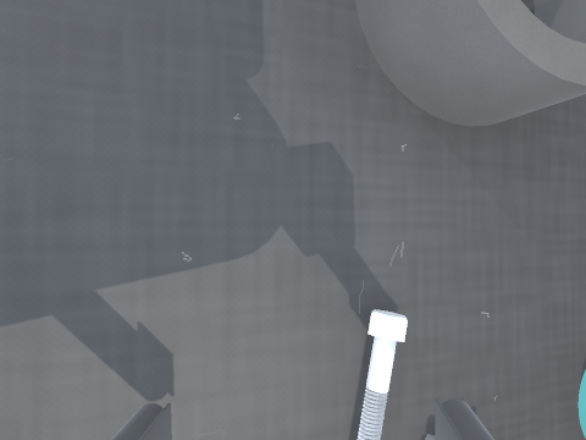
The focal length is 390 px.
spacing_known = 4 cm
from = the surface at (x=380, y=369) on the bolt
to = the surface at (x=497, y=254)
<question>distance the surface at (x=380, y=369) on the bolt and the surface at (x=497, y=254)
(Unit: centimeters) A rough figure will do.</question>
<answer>4 cm</answer>
